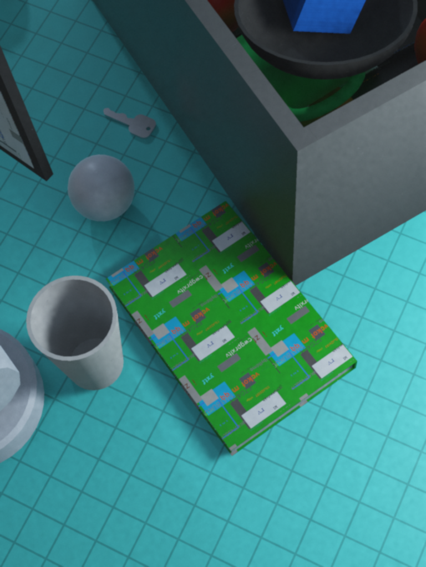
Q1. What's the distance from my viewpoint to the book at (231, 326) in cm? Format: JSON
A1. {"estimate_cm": 79.6}

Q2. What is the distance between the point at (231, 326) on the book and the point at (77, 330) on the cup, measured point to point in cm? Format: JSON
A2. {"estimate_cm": 12.3}

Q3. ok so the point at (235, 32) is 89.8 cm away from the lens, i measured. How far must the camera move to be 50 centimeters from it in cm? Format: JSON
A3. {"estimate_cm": 39.8}

